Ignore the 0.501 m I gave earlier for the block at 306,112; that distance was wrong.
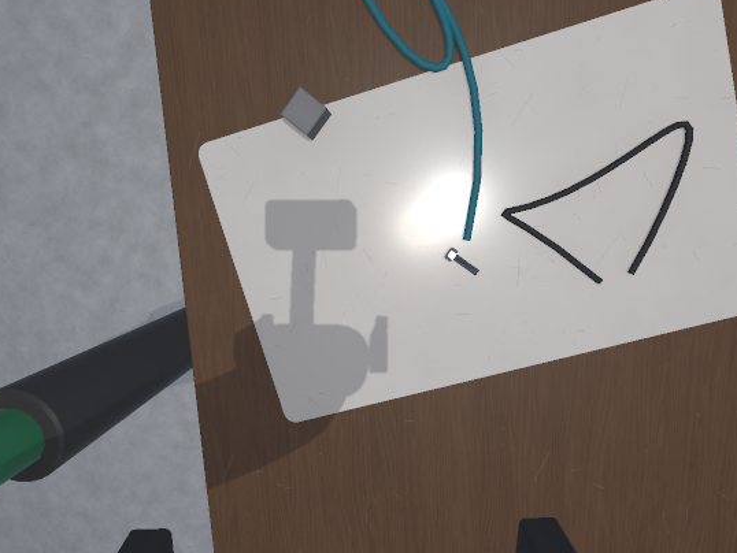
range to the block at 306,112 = 0.335 m
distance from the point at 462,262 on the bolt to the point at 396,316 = 0.071 m
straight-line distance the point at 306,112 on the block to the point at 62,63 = 1.347 m
